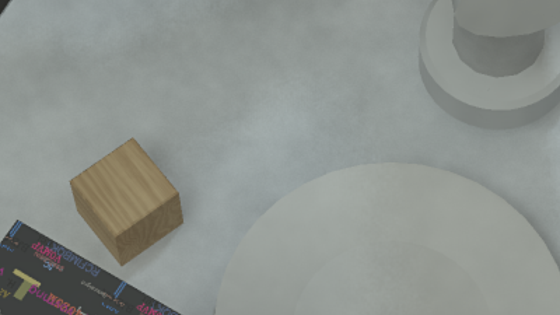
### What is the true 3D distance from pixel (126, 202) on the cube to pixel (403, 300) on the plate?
17 cm.

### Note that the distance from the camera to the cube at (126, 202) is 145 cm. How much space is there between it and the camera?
145 cm.

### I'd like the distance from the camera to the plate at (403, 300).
146 cm.

